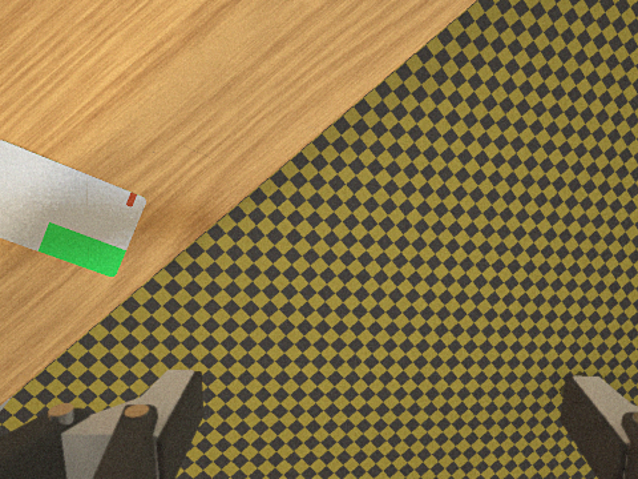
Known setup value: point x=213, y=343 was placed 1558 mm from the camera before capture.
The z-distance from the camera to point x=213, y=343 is 1558 mm.
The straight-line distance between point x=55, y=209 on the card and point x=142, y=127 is 90 mm.
